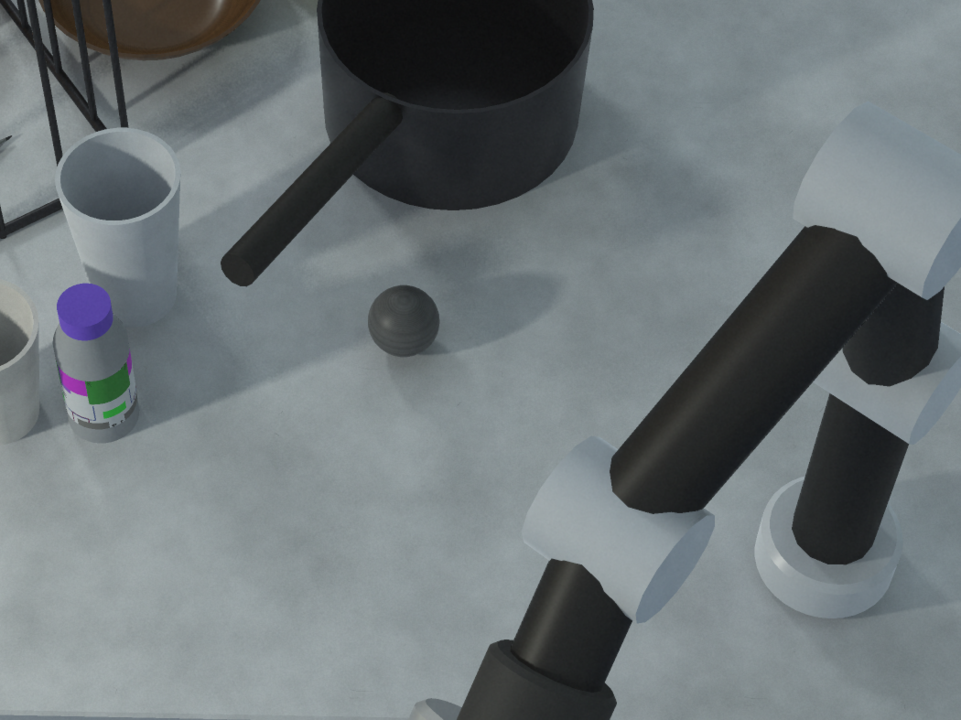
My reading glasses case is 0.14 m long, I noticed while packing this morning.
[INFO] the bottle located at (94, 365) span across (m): 0.04
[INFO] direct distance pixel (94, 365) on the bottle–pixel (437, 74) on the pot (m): 0.35
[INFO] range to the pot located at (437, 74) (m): 1.46
